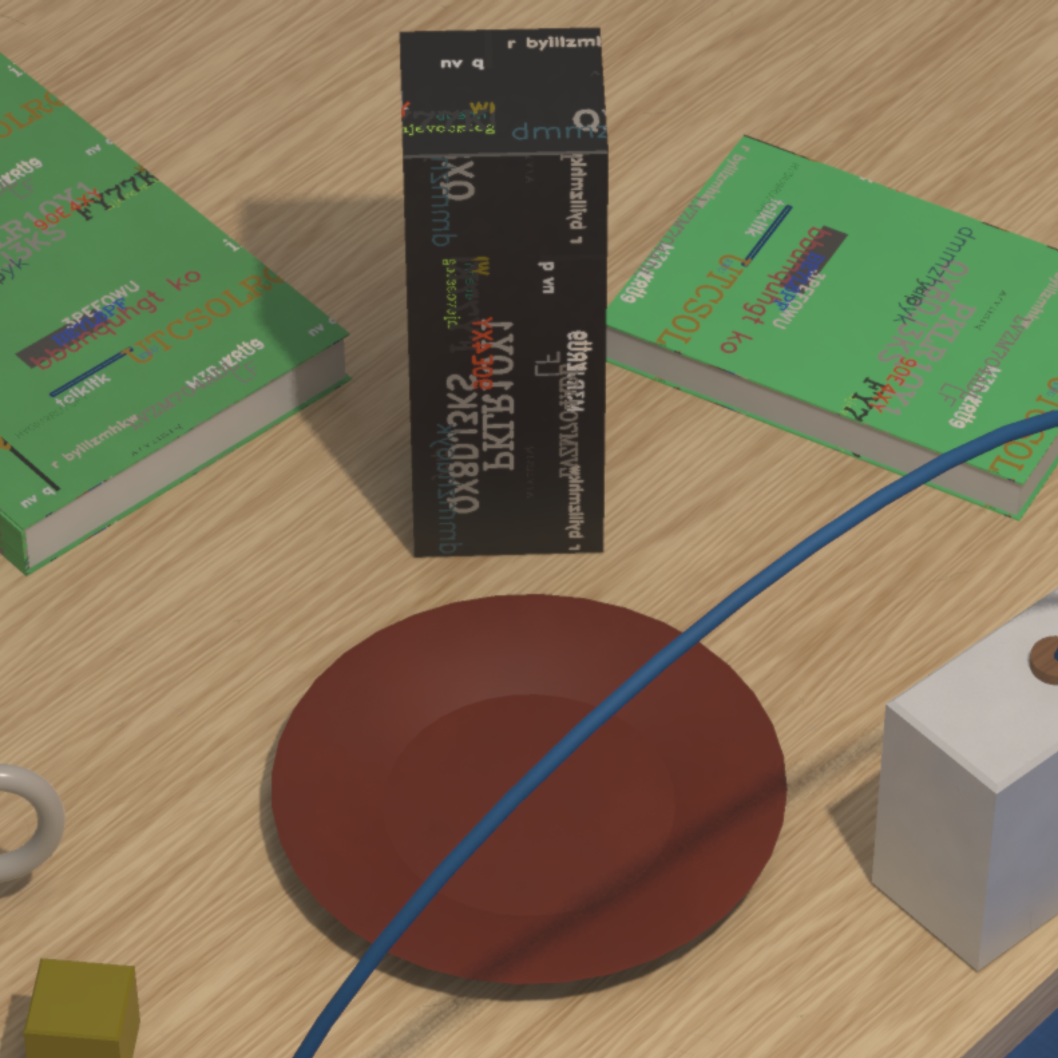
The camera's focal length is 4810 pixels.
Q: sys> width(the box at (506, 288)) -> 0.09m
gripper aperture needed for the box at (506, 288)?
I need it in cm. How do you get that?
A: Actual size = 9.0 cm (your figure)
No estimate is needed, so the answer is 9.0 cm.
